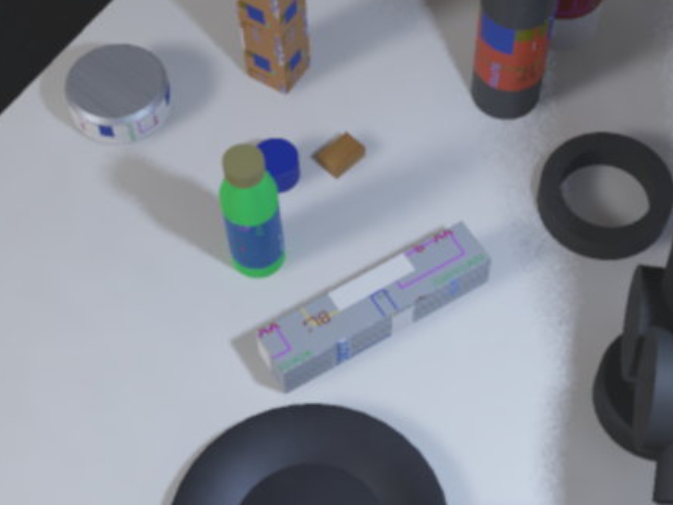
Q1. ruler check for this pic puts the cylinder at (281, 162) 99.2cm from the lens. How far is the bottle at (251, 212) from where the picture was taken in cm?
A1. 89cm

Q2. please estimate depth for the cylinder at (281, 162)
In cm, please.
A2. 99.2cm

